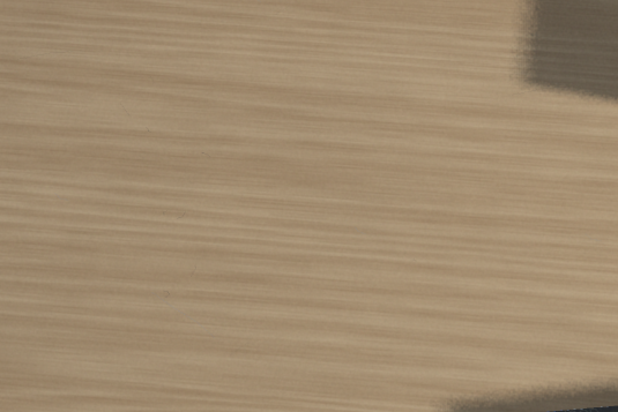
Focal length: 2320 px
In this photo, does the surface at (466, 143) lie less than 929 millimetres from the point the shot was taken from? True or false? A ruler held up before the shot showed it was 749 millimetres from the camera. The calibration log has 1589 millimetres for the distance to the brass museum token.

True.

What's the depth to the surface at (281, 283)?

697 millimetres.

